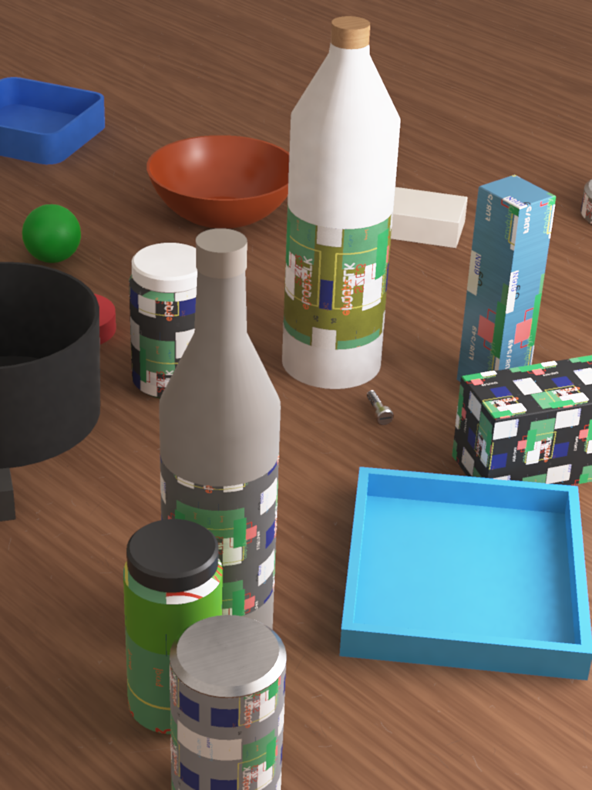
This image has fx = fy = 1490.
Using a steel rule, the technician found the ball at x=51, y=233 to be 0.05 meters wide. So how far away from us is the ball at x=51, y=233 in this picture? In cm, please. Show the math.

Actual size: about 5.0 cm (from the question)
Opposite edges: (22, 233), (80, 233)
Size in the image = 80 - 22 = 58 px
Distance = focal length * actual size / size in the image = 1490 * 5.0 / 58 = 128.4 cm
